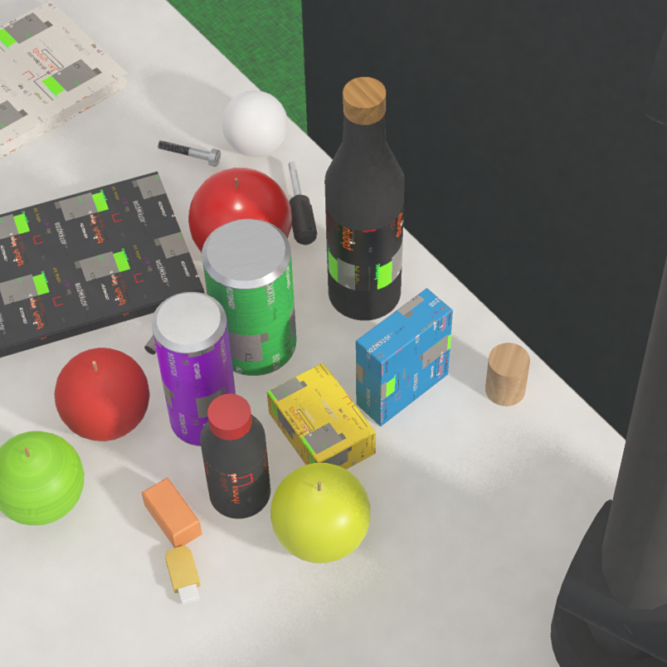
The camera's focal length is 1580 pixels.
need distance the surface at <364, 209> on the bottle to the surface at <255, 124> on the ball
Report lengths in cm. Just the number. 21.3
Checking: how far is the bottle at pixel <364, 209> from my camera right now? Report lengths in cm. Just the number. 116.2
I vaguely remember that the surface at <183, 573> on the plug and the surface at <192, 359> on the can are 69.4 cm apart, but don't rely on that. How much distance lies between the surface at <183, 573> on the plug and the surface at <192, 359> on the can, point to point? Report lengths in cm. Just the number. 15.8
